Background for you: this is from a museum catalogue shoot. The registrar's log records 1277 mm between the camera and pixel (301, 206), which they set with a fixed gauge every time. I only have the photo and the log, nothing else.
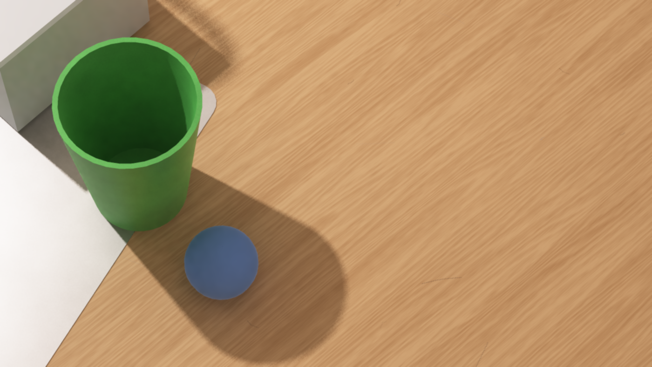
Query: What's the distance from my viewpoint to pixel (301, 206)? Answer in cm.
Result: 127.7
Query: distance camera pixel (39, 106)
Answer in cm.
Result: 129.2
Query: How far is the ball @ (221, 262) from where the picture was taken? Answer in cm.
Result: 119.2
